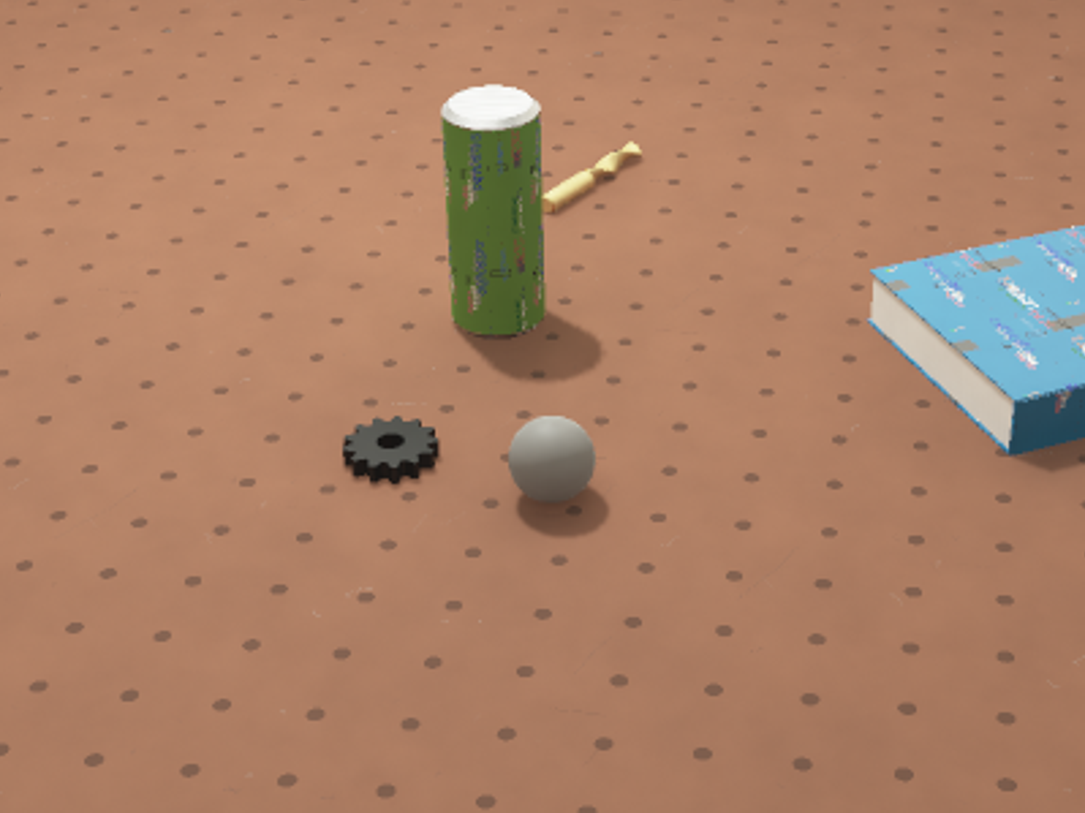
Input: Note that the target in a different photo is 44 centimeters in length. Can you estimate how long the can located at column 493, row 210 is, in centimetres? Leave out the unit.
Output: 14
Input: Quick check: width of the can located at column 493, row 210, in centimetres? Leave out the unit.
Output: 5.2
